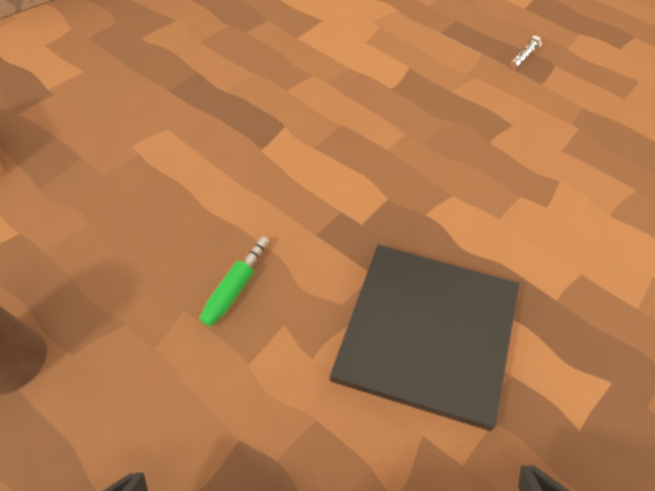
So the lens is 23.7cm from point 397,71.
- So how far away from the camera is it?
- 23.7cm
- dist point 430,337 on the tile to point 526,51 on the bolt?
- 16.6cm
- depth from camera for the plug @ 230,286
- 16.4cm
